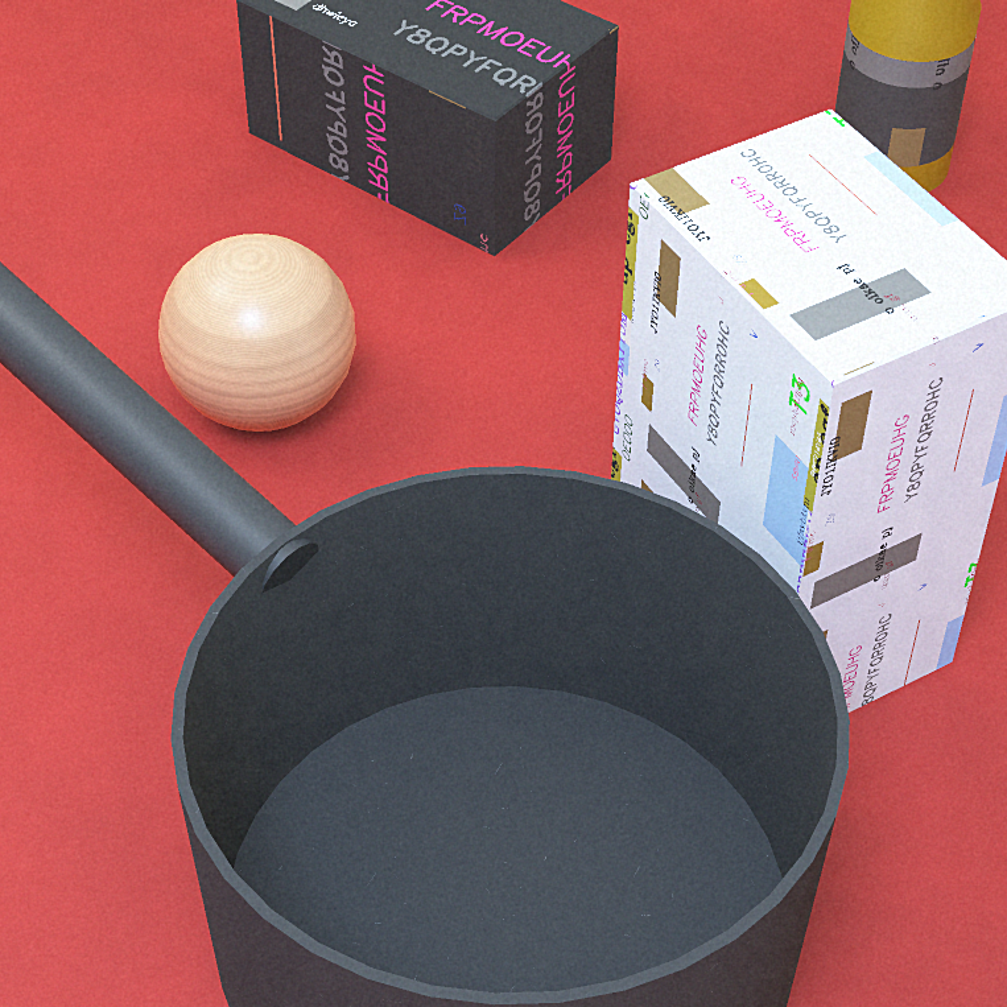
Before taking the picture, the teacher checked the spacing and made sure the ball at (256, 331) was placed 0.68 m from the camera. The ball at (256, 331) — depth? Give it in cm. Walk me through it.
Distance from the camera ≈ 68.0 cm, as given
There's nothing to calculate: the depth is 68.0 cm.
